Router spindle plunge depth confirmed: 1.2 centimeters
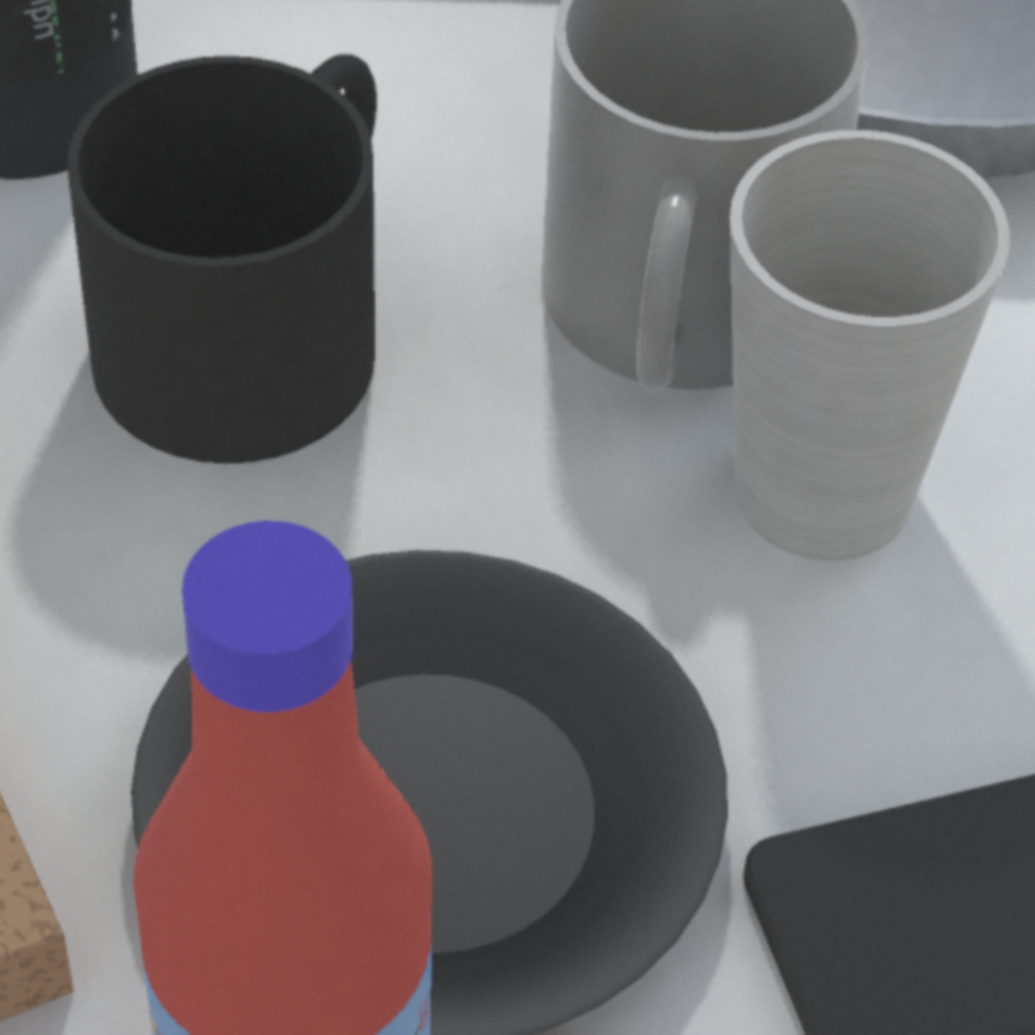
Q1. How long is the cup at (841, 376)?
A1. about 12.1 centimeters

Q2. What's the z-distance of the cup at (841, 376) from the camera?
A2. about 73 centimeters

